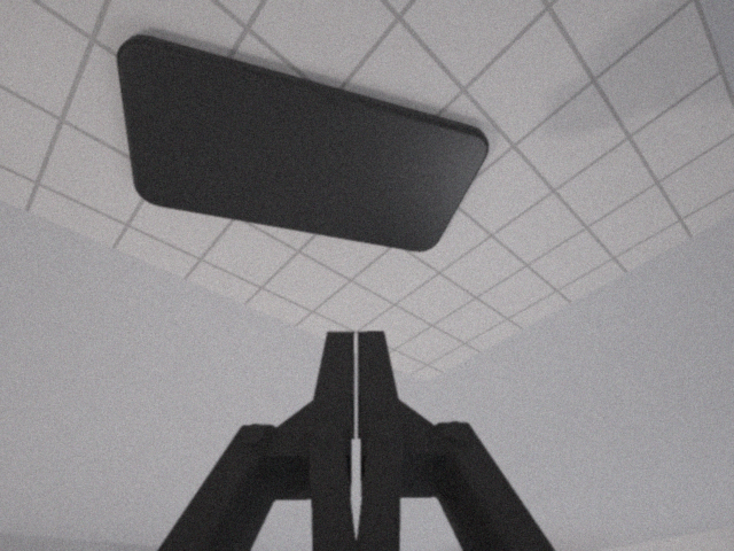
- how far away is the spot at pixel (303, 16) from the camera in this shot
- 14.5 centimeters
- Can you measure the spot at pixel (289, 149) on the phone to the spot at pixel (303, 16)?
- 5 centimeters
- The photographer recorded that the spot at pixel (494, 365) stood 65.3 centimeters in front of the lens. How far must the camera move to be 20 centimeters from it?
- 45.3 centimeters
